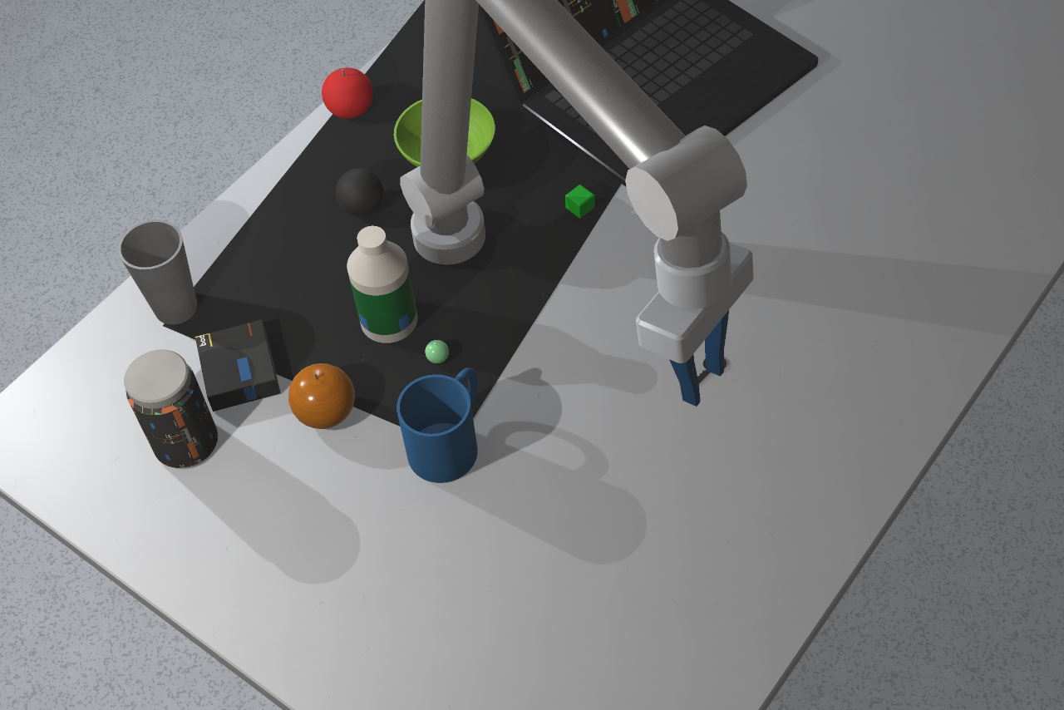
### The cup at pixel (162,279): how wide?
0.06 metres

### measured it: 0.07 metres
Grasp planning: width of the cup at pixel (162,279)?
0.07 metres

